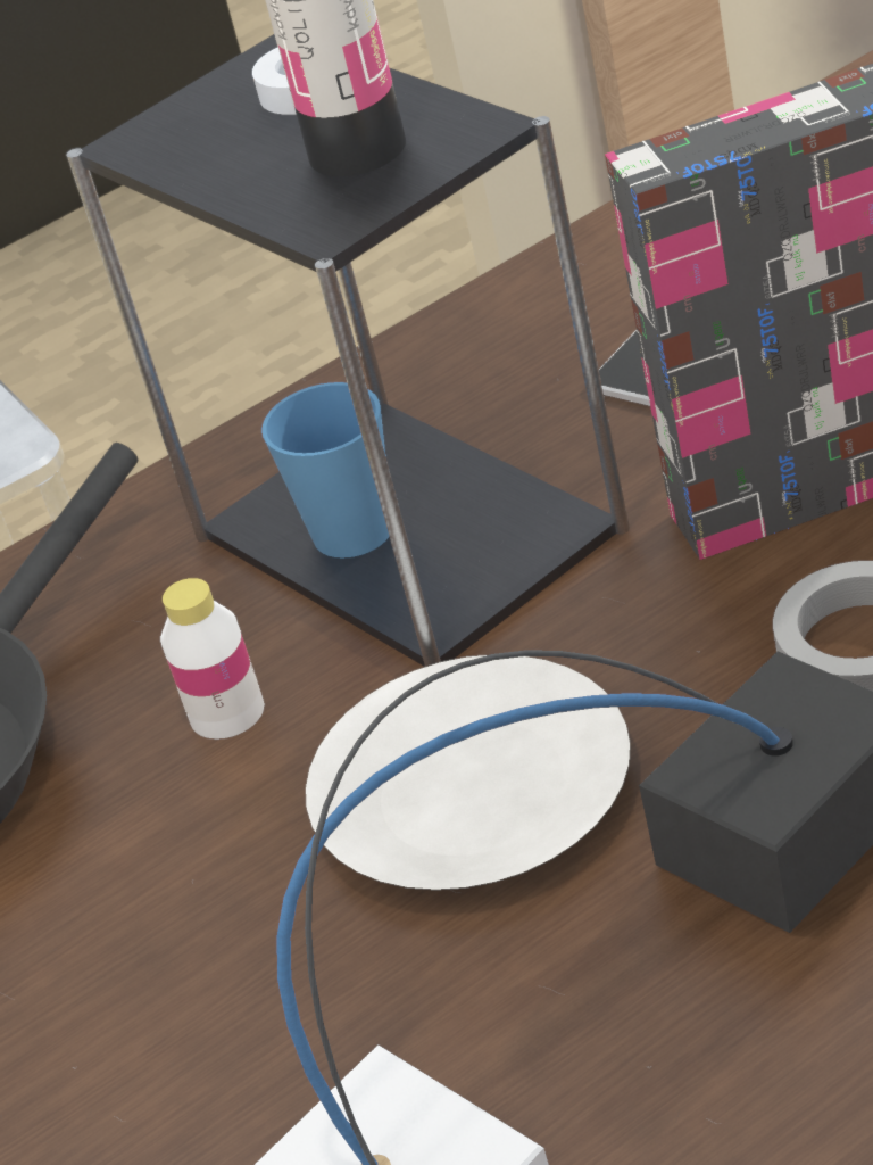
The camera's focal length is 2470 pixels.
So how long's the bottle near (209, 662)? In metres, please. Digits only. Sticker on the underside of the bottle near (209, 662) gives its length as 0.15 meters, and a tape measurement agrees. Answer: 0.15
